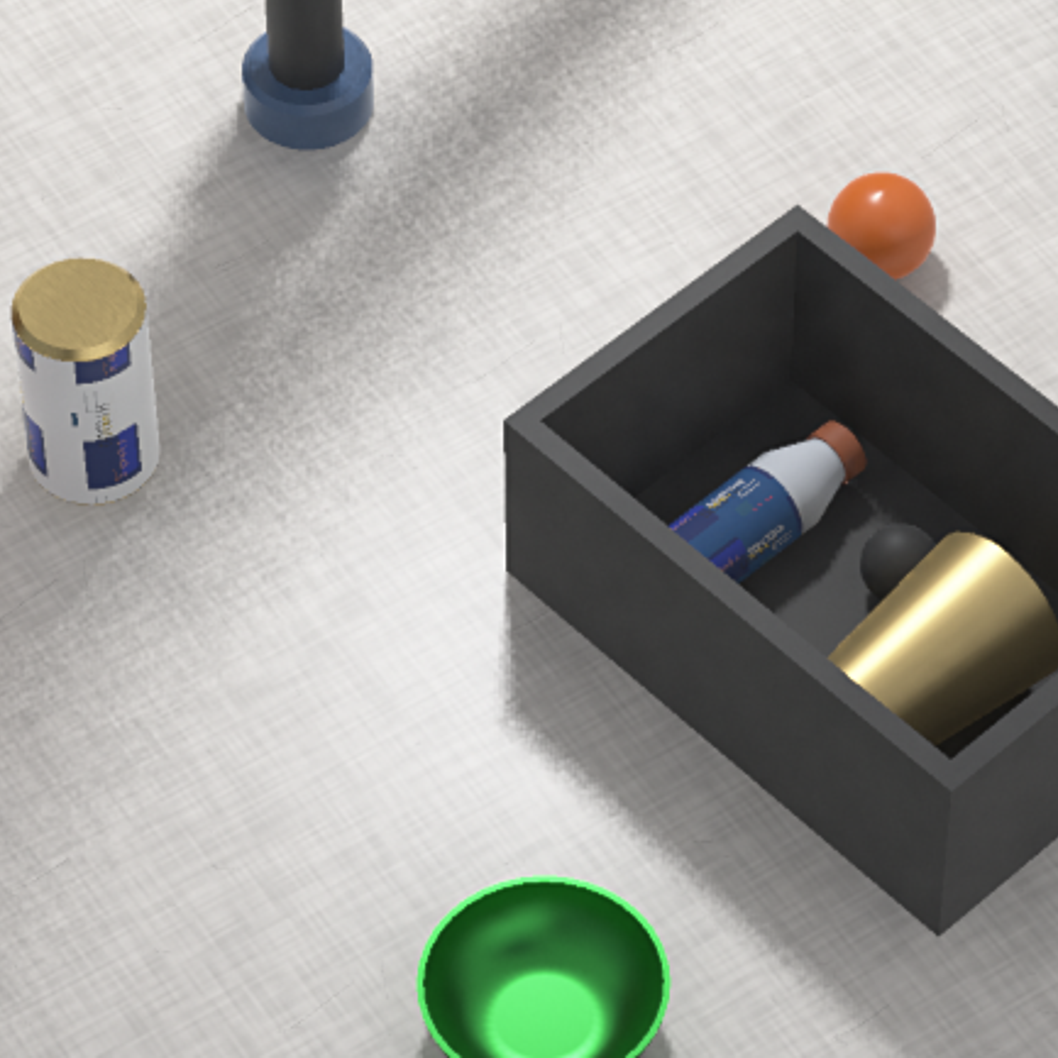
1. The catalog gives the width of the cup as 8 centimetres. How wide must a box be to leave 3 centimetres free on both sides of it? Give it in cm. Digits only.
14
